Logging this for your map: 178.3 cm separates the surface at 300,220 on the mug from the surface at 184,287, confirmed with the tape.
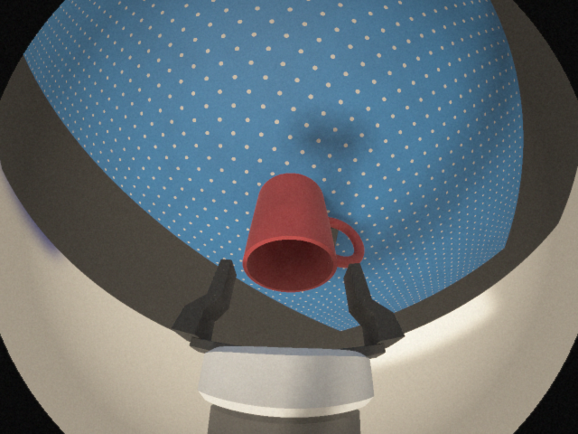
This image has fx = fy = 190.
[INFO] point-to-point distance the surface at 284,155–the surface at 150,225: 124.1 cm
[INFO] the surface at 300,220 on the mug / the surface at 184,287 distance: 178.3 cm
